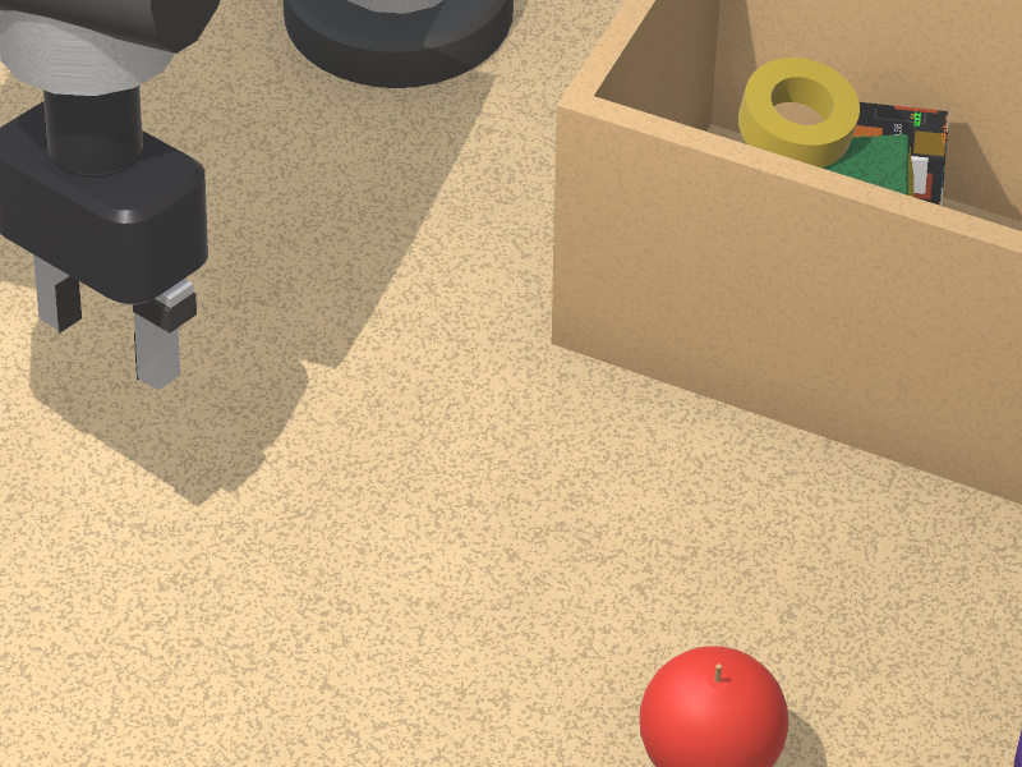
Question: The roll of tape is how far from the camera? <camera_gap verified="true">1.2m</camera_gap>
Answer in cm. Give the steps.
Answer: Distance ≈ 120.0 cm (from the question)
So the depth is 120.0 cm.
